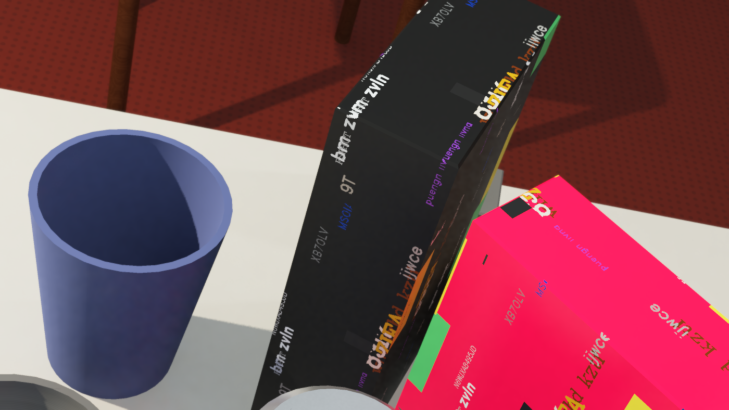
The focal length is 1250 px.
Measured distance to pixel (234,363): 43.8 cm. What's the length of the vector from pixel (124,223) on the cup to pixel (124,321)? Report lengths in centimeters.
5.2 cm
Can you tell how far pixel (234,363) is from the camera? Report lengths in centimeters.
43.8 cm
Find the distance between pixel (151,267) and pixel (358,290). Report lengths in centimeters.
6.3 cm
